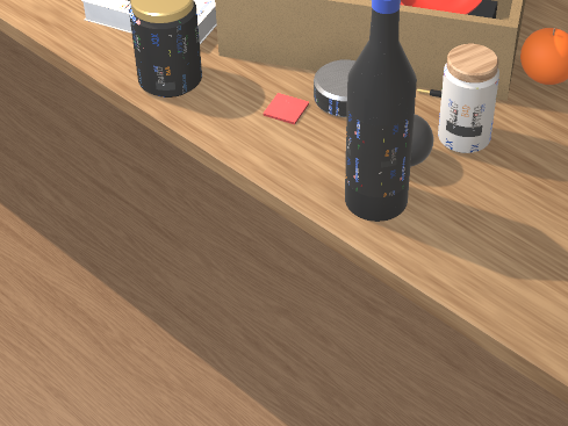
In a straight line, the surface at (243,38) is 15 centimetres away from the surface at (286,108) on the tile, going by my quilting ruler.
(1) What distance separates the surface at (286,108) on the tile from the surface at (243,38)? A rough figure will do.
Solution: 15 centimetres
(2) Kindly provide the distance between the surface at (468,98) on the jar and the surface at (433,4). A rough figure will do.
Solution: ~27 centimetres
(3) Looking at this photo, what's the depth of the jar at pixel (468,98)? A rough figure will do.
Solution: ~160 centimetres
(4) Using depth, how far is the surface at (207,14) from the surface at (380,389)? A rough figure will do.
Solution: ~90 centimetres
